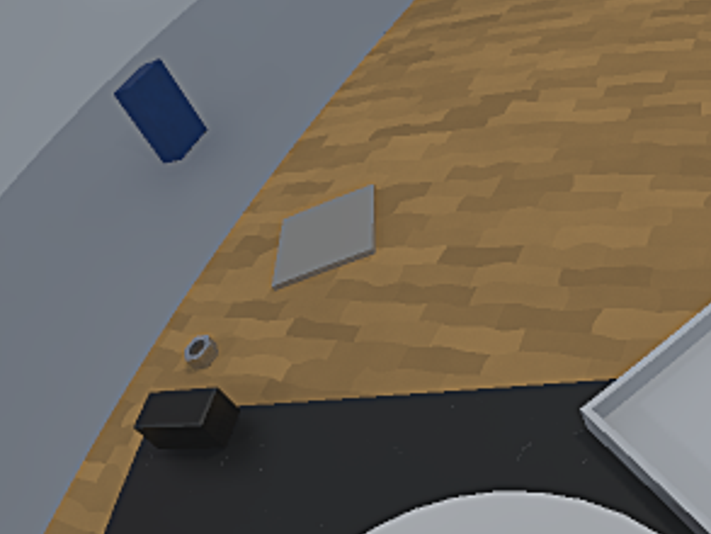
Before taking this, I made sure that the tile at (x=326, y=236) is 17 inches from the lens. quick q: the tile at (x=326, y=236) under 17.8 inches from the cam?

Yep.

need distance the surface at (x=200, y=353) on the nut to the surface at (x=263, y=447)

3.4 inches.

